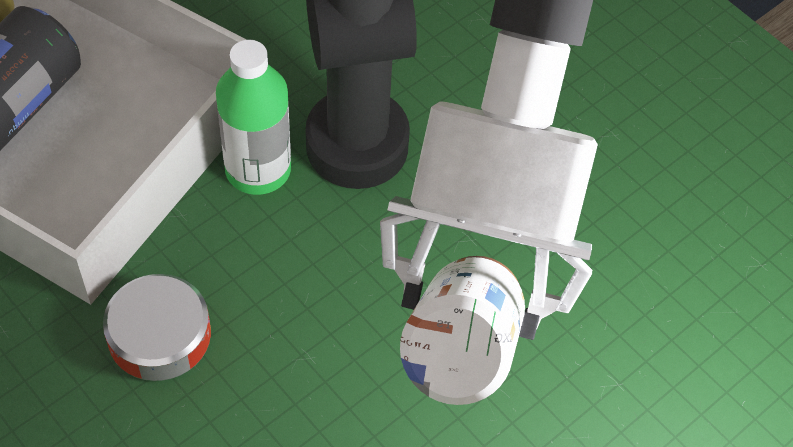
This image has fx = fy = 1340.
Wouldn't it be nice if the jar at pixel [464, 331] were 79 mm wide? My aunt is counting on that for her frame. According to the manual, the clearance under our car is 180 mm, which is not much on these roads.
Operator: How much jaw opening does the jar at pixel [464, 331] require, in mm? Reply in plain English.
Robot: Roughly 61 mm.
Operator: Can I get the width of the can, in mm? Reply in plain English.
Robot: I'd estimate 83 mm.
